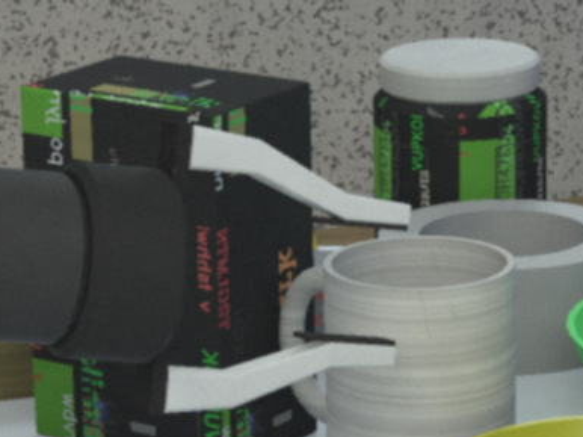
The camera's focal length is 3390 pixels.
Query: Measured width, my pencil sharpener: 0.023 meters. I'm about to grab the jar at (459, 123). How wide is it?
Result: The width of the jar at (459, 123) is 0.08 meters.
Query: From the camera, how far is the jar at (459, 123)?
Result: The distance from the camera to the jar at (459, 123) is 1.55 meters.
